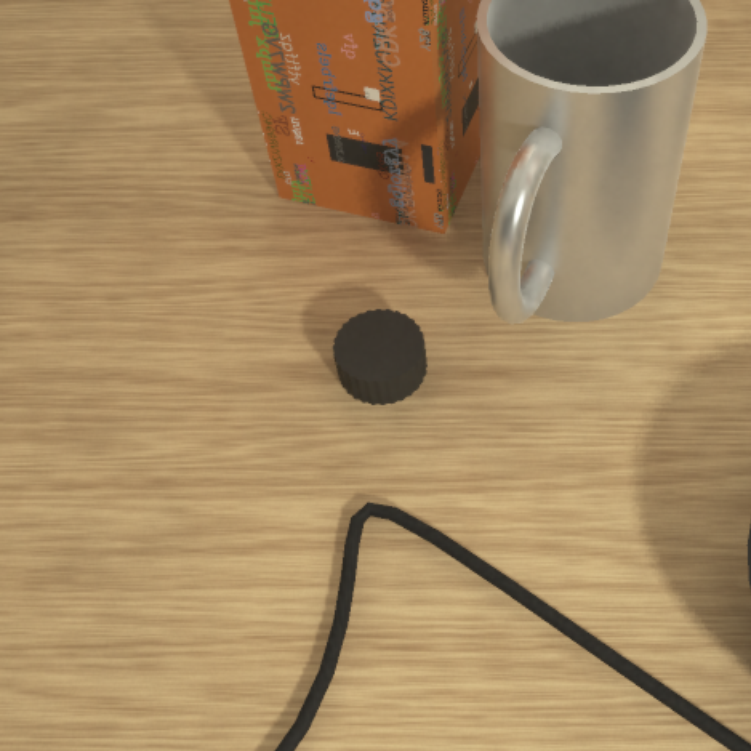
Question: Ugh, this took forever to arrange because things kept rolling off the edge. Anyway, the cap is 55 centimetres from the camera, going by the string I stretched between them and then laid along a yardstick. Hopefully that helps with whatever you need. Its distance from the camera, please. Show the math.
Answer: Depth = 55.0 cm (from the question)
Answer: 55.0 cm
